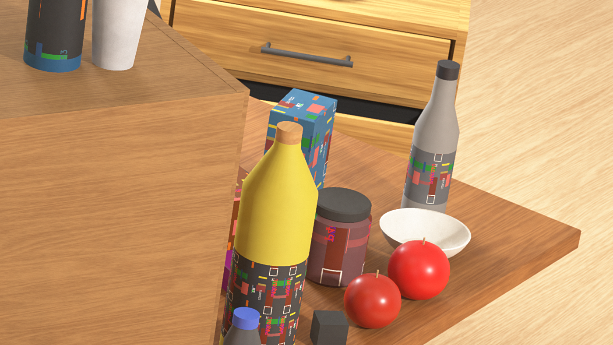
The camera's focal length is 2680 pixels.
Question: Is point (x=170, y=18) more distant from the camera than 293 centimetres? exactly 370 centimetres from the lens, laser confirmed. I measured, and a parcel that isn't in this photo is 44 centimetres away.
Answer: Yes.

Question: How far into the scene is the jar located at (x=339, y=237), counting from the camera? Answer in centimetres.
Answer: 268 centimetres.

